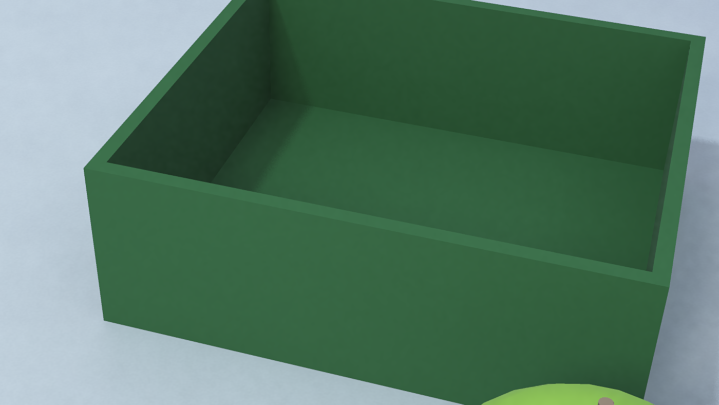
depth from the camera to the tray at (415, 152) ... 362mm
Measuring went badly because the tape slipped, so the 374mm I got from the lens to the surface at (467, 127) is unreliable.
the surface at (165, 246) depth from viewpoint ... 281mm
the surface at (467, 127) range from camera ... 369mm
